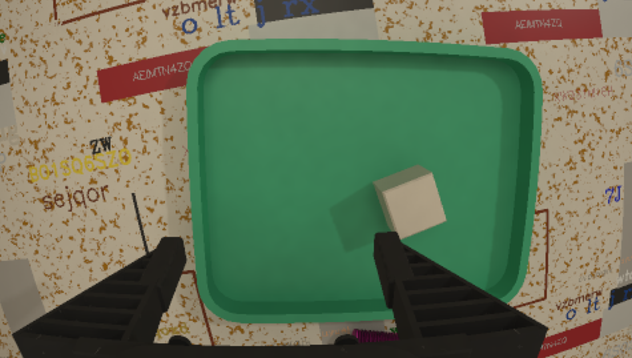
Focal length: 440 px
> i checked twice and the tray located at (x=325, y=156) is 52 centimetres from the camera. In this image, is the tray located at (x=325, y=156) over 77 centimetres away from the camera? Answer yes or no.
no
